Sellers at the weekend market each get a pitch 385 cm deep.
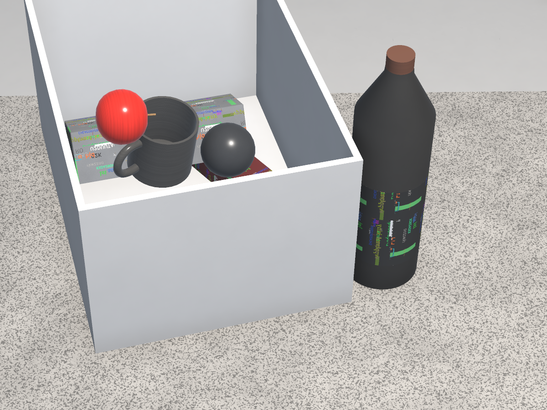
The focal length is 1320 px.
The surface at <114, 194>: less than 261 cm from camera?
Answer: Yes.
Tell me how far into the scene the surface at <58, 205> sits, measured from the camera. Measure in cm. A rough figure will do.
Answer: 165 cm.
